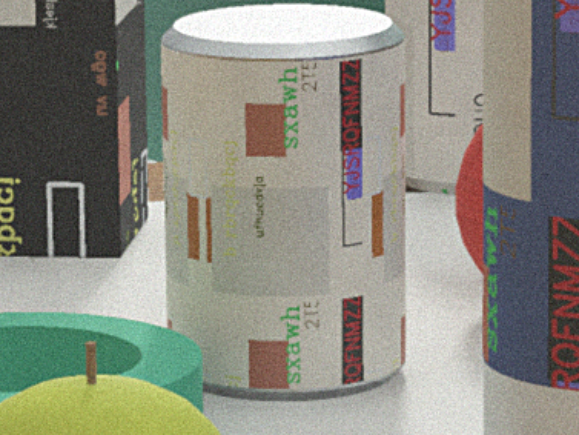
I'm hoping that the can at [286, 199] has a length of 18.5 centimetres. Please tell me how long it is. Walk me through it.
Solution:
Distance from the camera: about 115.1 cm
Edges: (283, 6), (283, 400)
Size in pixels = 400 - 6 = 394 px
Focal length: about 3780 px
Actual size = distance from the camera * size in pixels / focal length = 115.1 * 394 / 3780 = 12.0 cm
